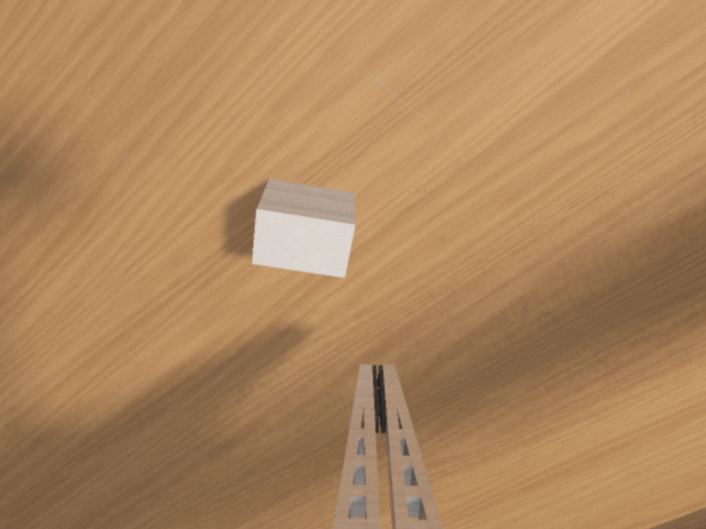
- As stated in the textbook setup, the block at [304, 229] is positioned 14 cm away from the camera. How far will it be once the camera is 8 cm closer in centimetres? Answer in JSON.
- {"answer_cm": 6}
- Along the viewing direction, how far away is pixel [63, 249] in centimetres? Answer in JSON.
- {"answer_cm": 17}
